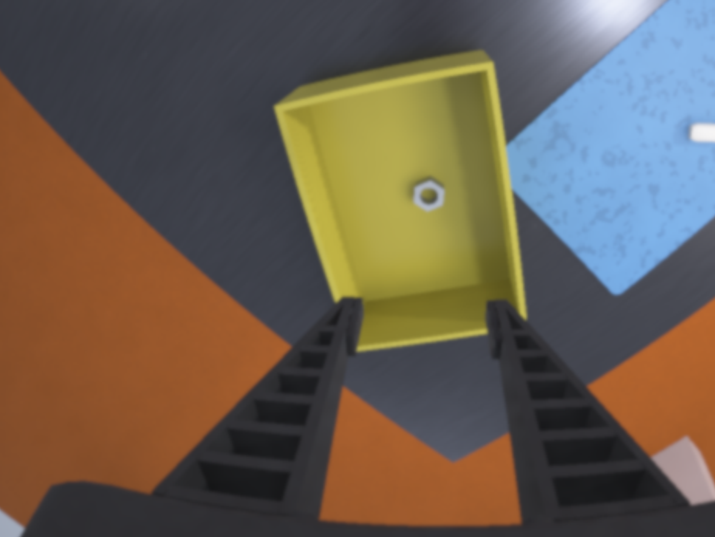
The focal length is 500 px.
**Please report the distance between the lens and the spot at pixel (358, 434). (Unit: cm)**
173.7

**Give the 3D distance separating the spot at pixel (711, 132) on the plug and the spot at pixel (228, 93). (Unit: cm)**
44.4

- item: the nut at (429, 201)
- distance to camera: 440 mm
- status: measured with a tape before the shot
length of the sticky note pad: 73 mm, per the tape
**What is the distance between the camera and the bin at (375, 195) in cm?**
45.2

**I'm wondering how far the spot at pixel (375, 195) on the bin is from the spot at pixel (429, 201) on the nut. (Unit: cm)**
5

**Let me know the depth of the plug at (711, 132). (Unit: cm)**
36.1

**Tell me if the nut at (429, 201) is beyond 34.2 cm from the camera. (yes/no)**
Yes.

